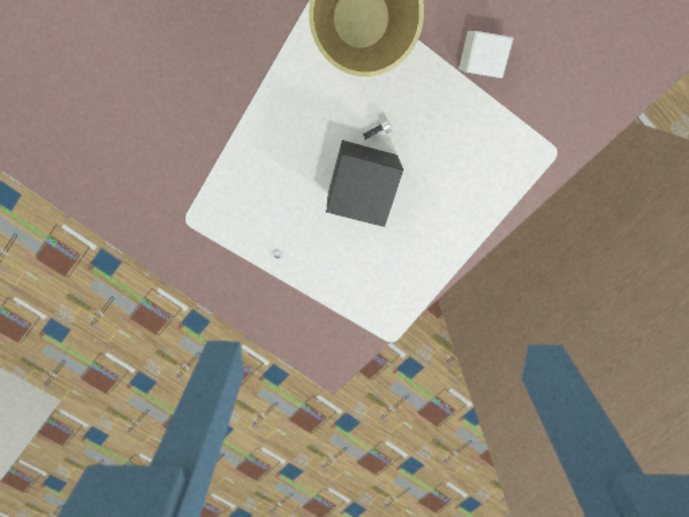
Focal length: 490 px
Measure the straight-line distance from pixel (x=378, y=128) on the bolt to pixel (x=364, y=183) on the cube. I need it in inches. about 2.4 in
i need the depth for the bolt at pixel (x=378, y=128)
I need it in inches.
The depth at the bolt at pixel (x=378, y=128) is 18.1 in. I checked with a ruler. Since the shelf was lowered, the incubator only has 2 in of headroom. 18.1 in
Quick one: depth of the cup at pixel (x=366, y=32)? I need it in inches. about 17 in
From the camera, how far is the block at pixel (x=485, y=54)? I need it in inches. about 16.3 in
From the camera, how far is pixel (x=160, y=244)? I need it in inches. about 20.6 in
